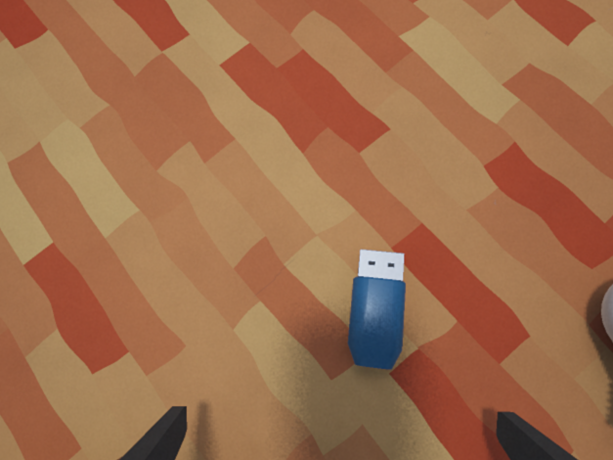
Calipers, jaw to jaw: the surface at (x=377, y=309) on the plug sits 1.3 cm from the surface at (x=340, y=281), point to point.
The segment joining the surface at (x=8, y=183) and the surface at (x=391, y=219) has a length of 10.7 cm.
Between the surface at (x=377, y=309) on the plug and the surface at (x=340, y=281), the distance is 1.3 cm.
